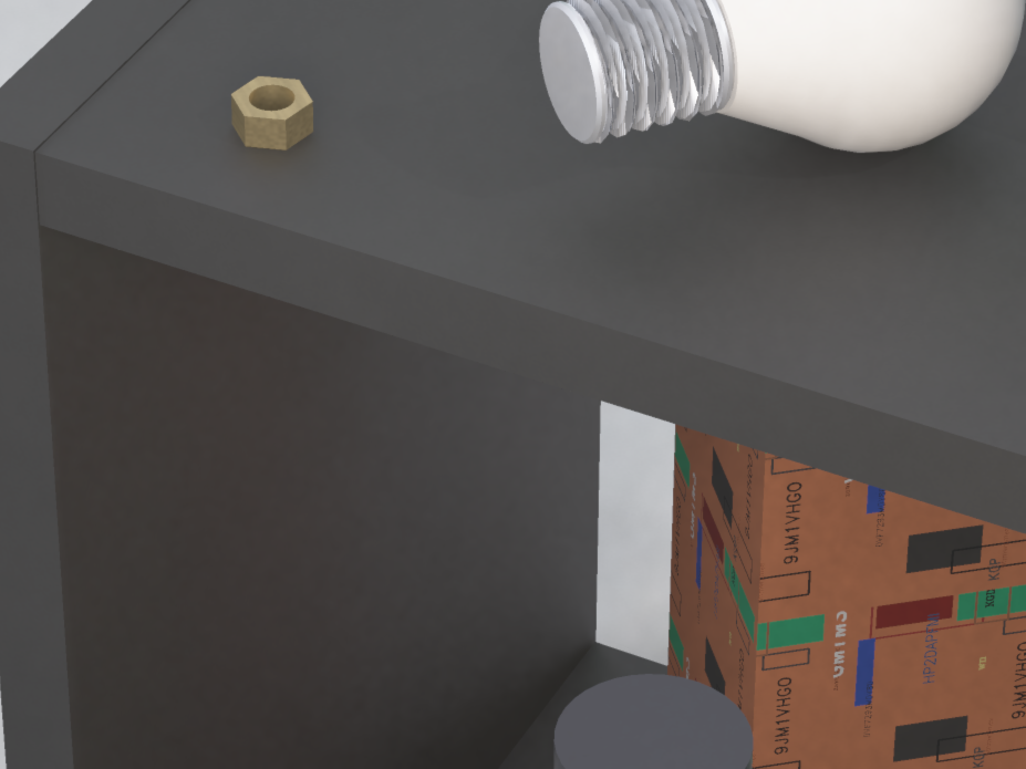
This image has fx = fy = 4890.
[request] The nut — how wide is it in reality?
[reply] 14 mm wide.
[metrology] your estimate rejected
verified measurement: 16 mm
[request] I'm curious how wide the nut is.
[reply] 16 mm wide.
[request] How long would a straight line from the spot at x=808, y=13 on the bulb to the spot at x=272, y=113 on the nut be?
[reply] Straight line: 110 mm.
